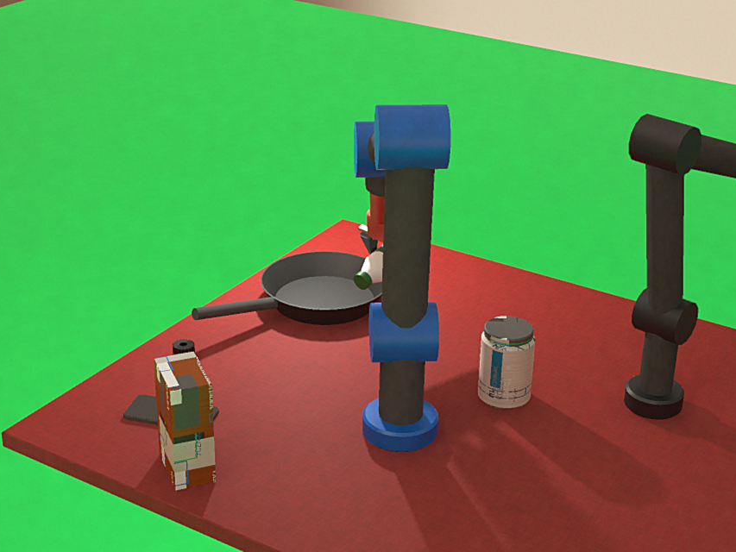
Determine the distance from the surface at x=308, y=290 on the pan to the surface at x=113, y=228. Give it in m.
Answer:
2.45
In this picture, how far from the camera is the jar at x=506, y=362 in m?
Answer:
2.13
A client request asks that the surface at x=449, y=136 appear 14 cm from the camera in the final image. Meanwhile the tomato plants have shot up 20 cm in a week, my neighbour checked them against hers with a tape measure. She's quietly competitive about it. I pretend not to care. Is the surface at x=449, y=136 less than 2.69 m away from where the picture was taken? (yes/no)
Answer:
yes
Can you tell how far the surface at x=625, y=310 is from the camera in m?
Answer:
2.49
